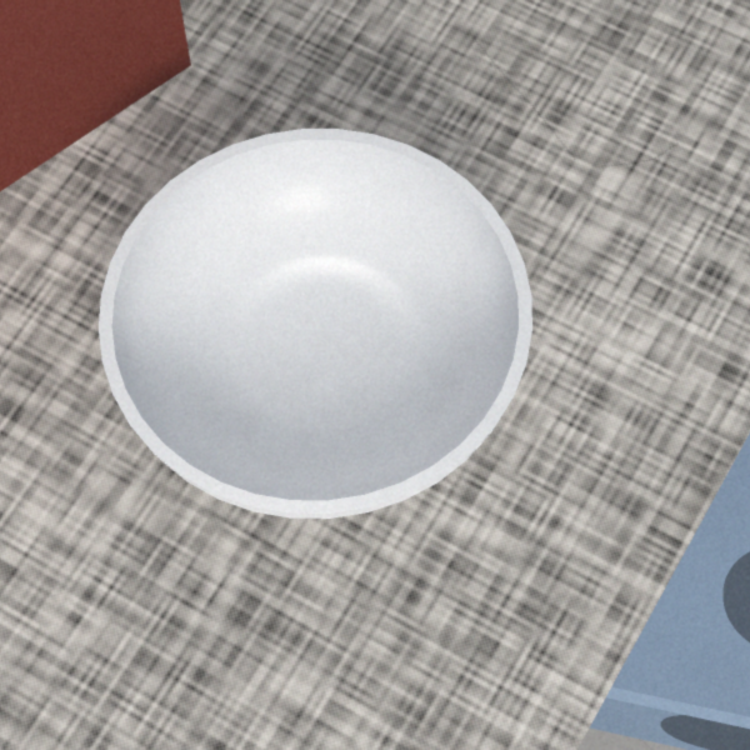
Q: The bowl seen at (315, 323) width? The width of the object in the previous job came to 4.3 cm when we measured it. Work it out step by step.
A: Distance from the camera ≈ 42.8 cm
Edge pixels: (99, 323), (531, 323)
Size in pixels = 531 - 99 = 432 px
Focal length ≈ 1930 px
Real size = distance from the camera × size in pixels / focal length = 42.8 × 432 / 1930 = 9.6 cm
